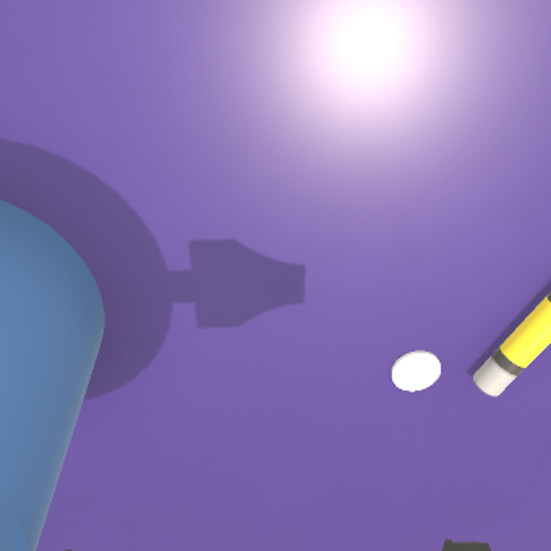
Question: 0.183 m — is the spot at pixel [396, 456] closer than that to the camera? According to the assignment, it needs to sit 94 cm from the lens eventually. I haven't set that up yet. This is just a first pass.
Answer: No

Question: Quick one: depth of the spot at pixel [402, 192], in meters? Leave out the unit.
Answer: 0.193

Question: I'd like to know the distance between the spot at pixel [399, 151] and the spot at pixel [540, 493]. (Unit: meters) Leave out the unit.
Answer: 0.199

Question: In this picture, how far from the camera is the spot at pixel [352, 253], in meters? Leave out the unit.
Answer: 0.203

